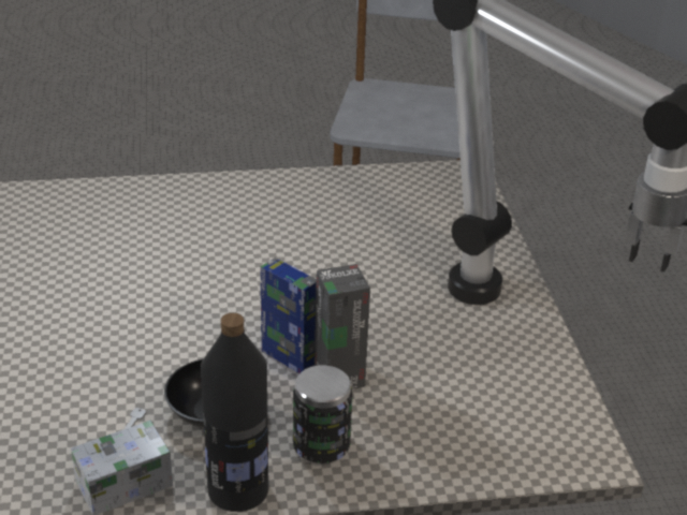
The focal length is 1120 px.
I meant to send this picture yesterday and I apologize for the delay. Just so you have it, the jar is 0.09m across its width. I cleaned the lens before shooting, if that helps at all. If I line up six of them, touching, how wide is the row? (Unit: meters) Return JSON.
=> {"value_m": 0.54}
